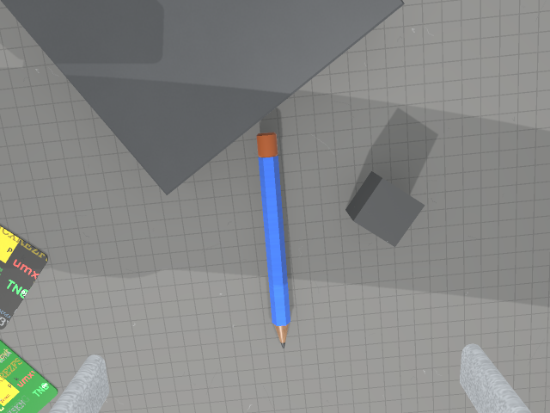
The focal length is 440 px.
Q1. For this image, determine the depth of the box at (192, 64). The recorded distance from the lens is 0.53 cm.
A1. Roughly 18.2 cm. The 0.53 cm figure must have the wrong number or unit.

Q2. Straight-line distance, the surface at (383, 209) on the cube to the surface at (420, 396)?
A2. 12.4 cm

